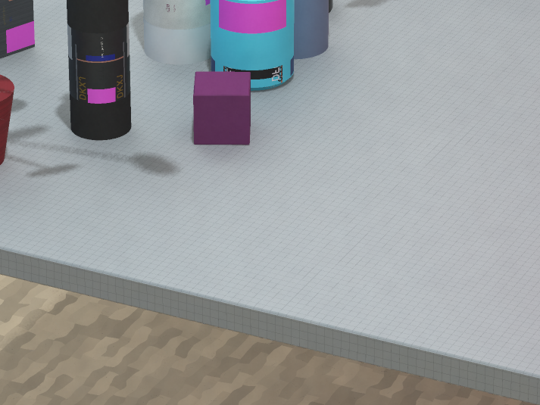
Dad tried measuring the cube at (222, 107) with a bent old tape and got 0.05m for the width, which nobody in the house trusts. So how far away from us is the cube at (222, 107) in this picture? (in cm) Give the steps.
True span ≈ 5.5 cm
Endpoints: (193, 108), (250, 108)
Span in the image = 250 - 193 = 57 px
Focal length ≈ 3040 px
Distance = focal length * true span / span in the image = 3040 * 5.5 / 57 = 293.3 cm
